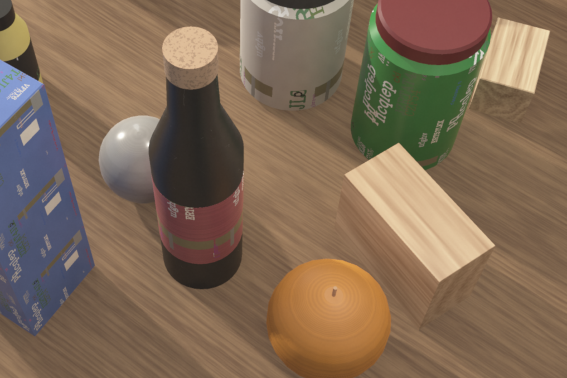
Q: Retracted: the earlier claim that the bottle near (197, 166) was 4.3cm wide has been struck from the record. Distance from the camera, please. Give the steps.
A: Actual size ≈ 5.8 cm
Opposite edges: (149, 158), (243, 158)
Apparent size = 243 - 149 = 94 px
Focal length ≈ 900 px
Depth = focal length × actual size / apparent size = 900 × 5.8 / 94 = 55.5 cm
